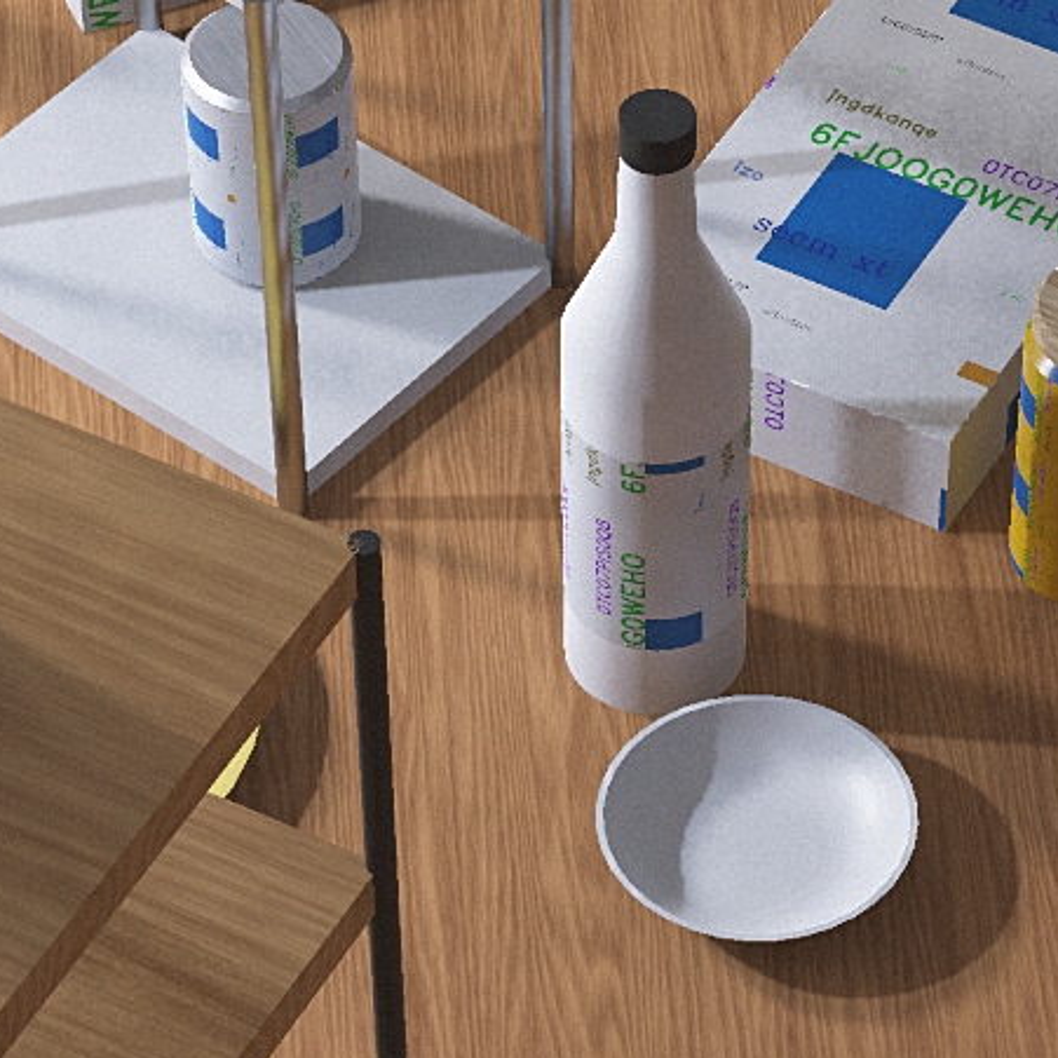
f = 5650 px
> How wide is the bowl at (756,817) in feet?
My estimate is 0.4 ft.
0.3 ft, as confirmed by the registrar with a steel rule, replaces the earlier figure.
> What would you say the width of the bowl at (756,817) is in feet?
From what you told me, 0.3 ft.
